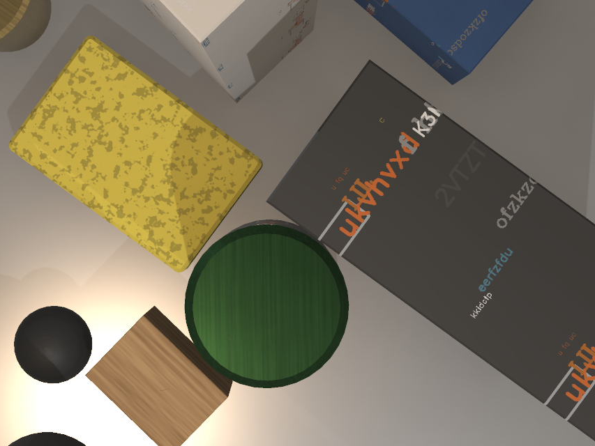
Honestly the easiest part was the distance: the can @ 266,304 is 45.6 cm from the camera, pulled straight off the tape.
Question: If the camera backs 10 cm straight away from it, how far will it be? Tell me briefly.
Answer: It works out to 55.6 cm.

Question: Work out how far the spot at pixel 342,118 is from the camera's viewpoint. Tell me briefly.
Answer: That's 36.9 cm.

